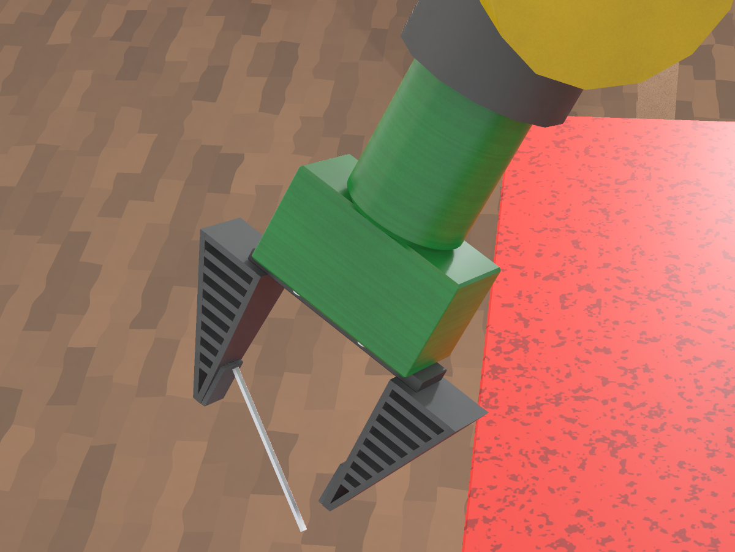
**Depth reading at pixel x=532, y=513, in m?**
1.305 m.

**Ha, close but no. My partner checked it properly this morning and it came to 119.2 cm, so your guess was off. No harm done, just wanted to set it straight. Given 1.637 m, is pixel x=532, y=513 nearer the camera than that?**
Yes.

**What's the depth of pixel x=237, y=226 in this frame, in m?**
0.718 m.

